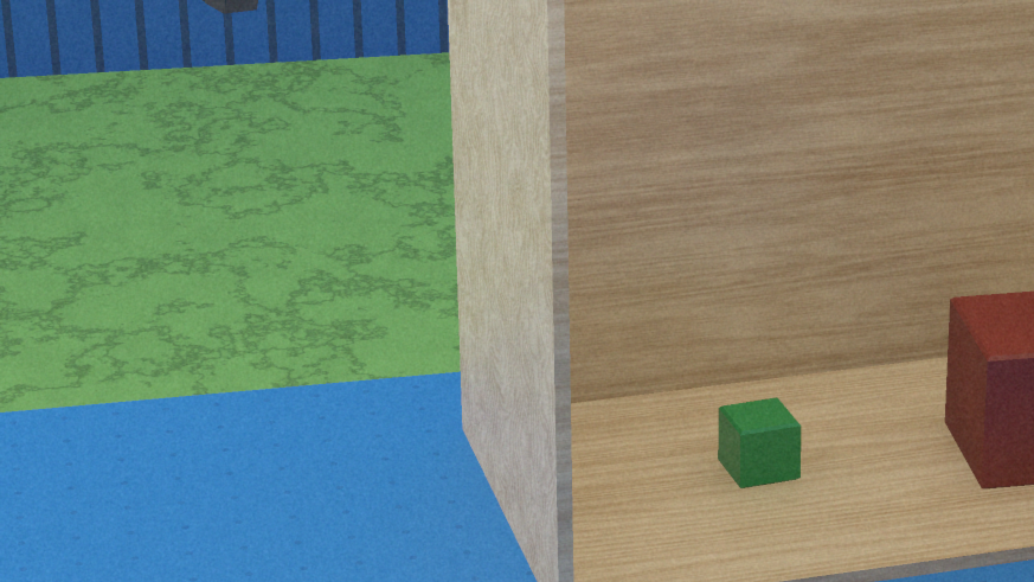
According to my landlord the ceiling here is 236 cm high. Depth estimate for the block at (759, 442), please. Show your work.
Real size ~ 3.6 cm
Edge pixels: (718, 449), (801, 436)
Size in the image = sqrt((801 - 718)**2 + (449 - 436)**2) = 84 px
Focal length ~ 3340 px
Depth = focal length * real size / size in the image = 3340 * 3.6 / 84 = 143.1 cm
